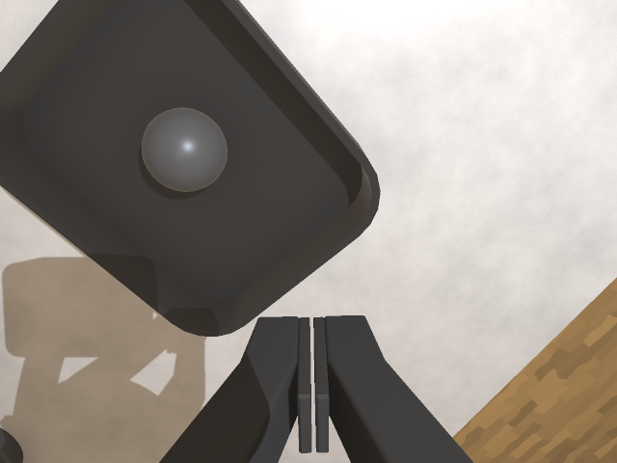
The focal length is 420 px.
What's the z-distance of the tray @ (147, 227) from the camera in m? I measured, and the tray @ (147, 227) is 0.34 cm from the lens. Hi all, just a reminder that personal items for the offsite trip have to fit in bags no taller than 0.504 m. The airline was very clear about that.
About 0.344 m, going by the photo. Is 0.34 cm a typo?

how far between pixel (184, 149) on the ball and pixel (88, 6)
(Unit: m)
0.104 m.

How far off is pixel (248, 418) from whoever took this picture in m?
0.07 m.

